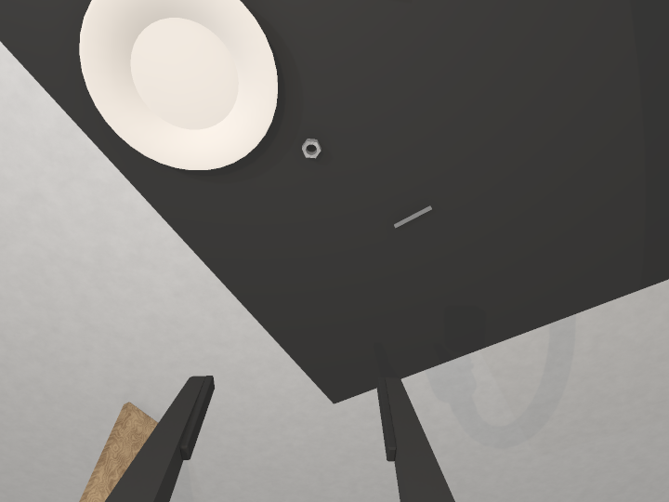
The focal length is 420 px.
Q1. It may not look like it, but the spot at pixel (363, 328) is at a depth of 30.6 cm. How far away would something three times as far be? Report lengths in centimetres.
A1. 91.8 cm

